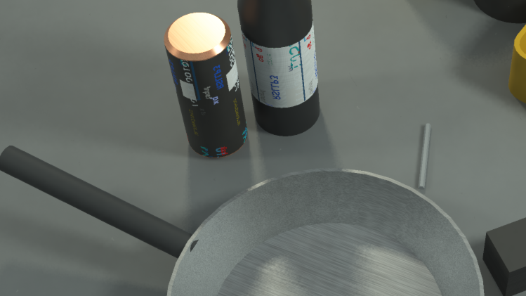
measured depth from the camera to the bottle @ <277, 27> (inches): 32
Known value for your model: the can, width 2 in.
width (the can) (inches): 2
